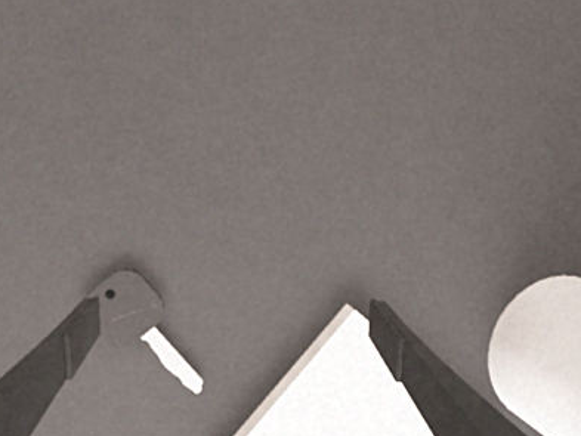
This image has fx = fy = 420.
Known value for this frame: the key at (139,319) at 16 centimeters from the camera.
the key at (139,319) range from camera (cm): 16
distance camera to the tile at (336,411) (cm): 18.2
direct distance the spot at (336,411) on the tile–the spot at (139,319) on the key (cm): 8.9
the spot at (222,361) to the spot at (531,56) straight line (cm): 18.4
